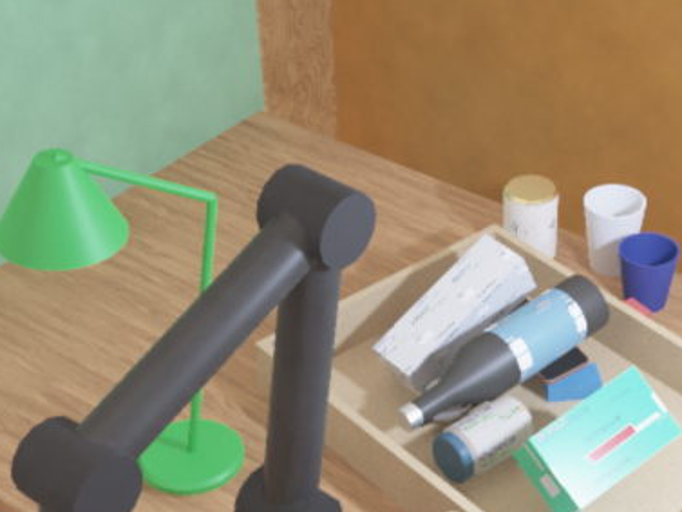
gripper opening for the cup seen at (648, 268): 0.2 feet
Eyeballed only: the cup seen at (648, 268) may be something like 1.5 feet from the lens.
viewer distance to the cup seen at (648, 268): 6.7 feet
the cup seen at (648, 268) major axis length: 0.3 feet
